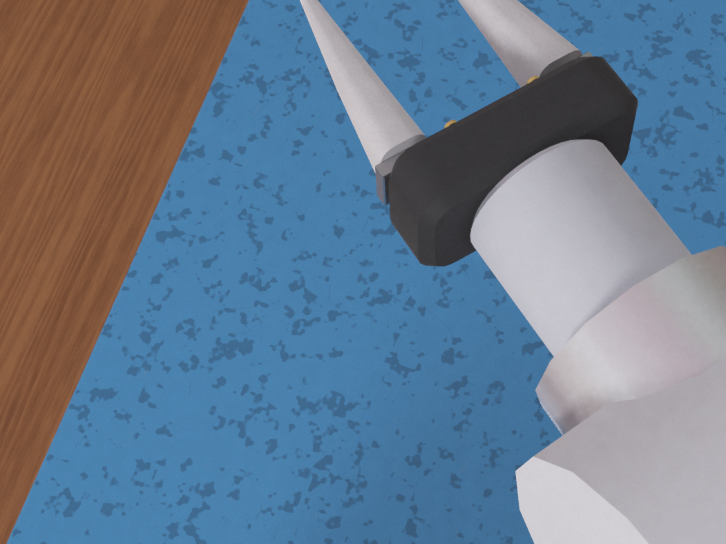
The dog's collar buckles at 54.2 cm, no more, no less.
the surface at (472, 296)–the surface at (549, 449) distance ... 40.9 cm
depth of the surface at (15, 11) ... 187.8 cm
